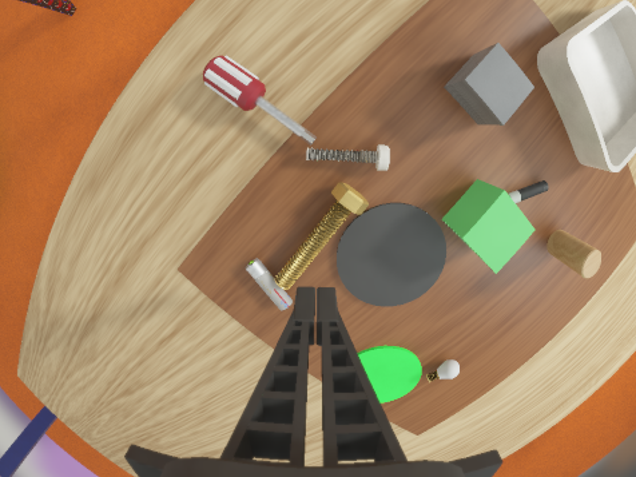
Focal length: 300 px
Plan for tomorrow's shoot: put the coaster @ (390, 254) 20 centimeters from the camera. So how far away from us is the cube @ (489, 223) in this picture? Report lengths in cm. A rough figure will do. 19
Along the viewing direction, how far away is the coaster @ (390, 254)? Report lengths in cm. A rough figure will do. 25
